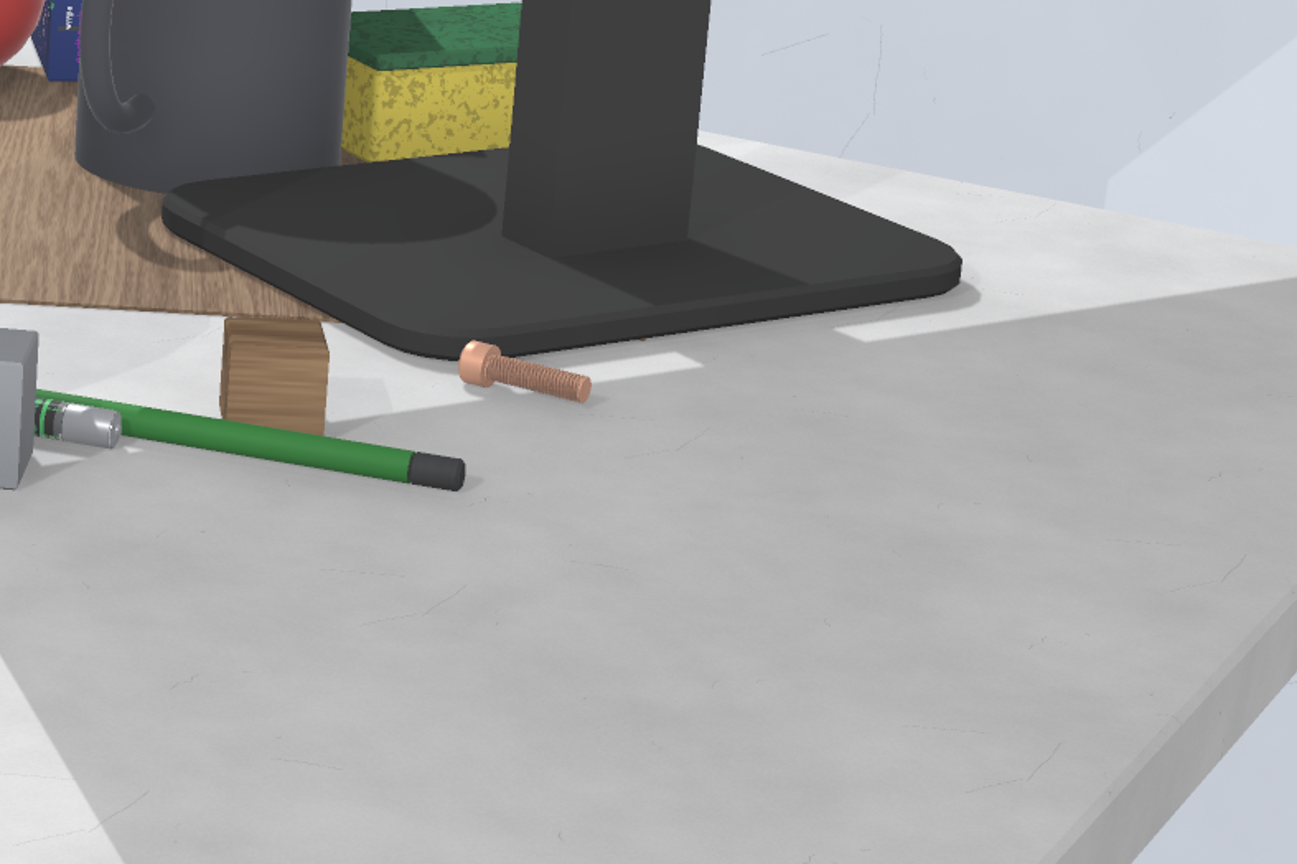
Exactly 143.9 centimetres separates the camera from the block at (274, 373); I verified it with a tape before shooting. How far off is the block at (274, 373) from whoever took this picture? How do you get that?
Distance = 143.9 cm (as stated)
So the depth is 143.9 cm.
